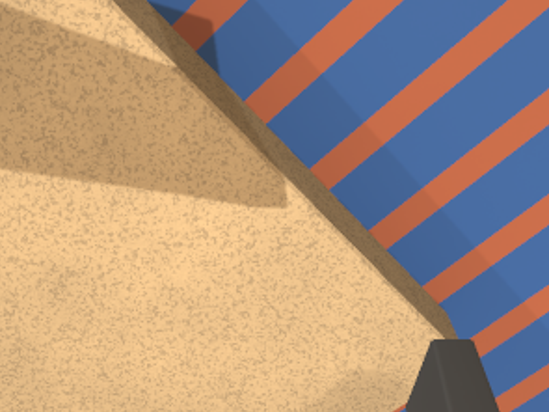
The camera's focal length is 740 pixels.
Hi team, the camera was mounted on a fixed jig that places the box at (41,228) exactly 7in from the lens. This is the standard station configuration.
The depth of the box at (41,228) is 7in.
